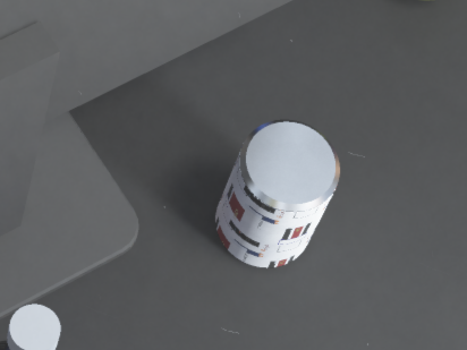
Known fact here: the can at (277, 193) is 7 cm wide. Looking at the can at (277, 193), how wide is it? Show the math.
Physical span = 7.0 cm (as stated)
Answer: 7.0 cm
